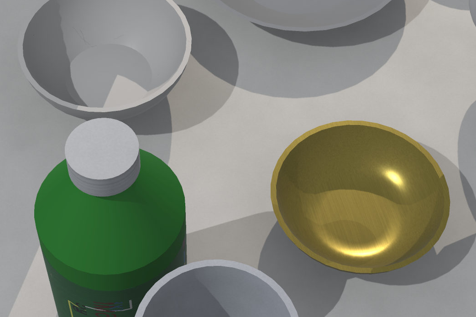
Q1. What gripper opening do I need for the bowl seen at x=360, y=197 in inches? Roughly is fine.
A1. 4in.

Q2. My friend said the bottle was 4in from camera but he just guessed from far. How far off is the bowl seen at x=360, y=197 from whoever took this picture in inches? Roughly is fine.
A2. 23in.

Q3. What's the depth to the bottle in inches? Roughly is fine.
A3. 17in.

